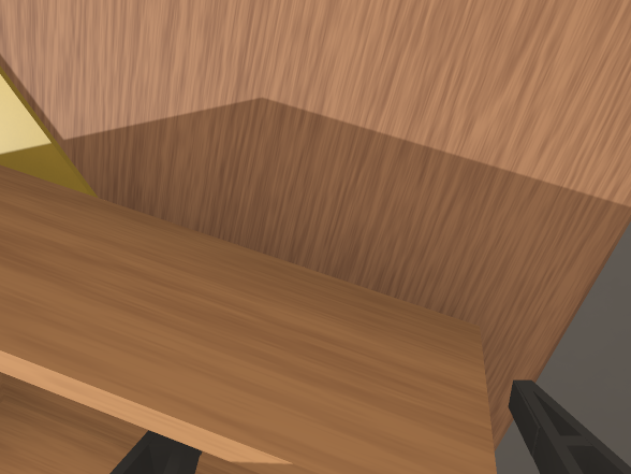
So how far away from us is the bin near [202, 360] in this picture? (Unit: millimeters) It's 124 mm away.
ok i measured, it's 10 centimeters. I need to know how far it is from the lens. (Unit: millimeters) The camera is 100 mm from the bin near [202, 360].
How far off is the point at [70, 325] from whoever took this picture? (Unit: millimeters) That's 100 mm.
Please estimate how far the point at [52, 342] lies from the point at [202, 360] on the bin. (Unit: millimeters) It comes to 29 mm.
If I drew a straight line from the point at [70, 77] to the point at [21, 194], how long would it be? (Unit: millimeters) Straight line: 36 mm.
